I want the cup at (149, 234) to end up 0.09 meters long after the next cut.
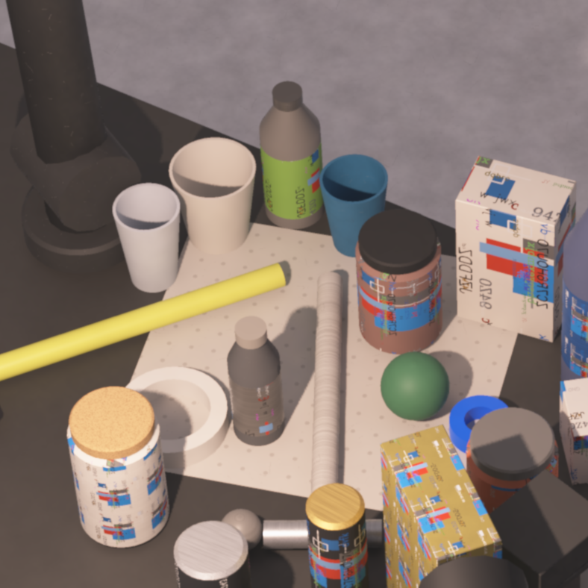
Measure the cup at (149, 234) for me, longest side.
approx. 0.11 meters
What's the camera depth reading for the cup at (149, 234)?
approx. 3.24 meters
